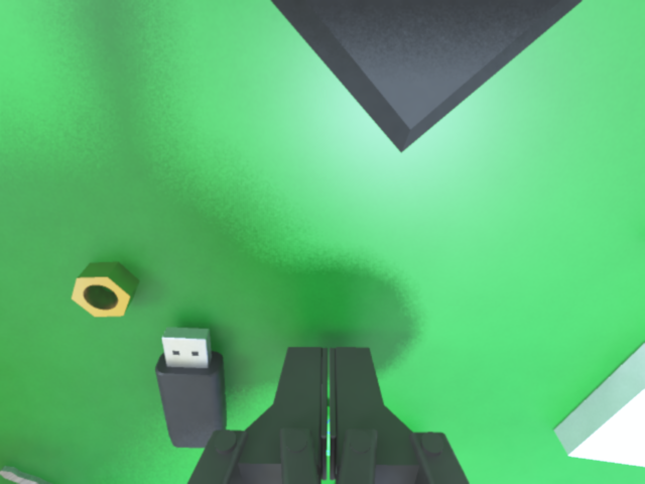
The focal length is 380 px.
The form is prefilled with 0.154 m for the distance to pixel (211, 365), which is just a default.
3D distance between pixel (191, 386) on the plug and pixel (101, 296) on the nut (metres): 0.036
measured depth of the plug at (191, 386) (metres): 0.111
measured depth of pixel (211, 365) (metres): 0.112
